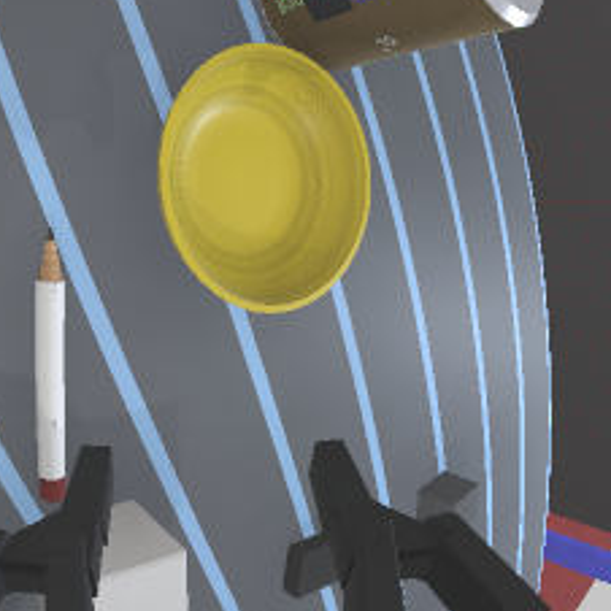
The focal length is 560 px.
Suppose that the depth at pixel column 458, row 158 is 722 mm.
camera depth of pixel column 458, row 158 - 722 mm
